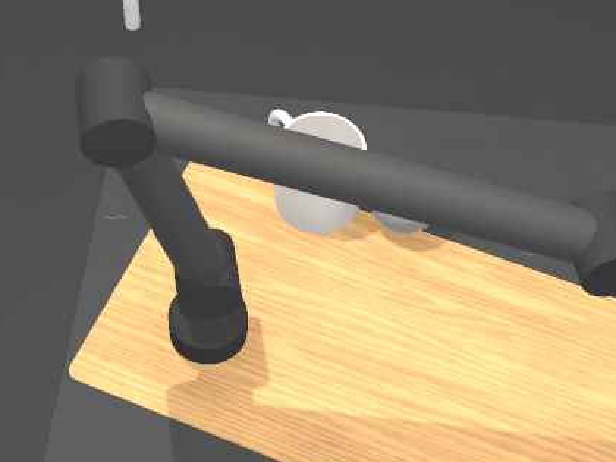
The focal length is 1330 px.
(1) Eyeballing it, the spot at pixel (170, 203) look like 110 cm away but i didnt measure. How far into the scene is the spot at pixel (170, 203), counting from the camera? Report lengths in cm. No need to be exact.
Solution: About 99 cm.
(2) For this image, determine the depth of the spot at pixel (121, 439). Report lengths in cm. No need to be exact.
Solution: About 112 cm.
